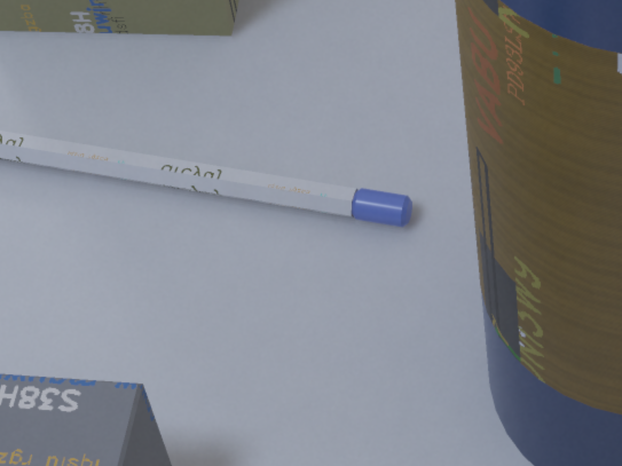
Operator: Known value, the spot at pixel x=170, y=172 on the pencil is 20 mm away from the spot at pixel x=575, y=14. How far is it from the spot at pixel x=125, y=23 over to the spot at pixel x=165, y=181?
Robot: 5.5cm
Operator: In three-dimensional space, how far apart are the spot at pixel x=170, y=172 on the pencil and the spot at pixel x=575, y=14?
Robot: I think there's been a mix-up: it looks like 20cm, not 20 mm.
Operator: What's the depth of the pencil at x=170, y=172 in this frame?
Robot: 48.8cm
